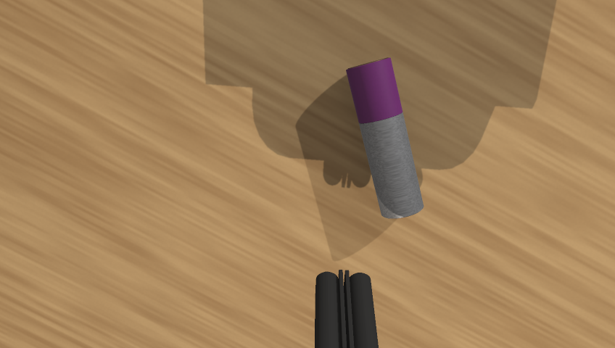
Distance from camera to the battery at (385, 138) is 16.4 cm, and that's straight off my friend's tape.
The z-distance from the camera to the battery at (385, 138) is 16.4 cm.
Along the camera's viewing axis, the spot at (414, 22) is 17 cm out.
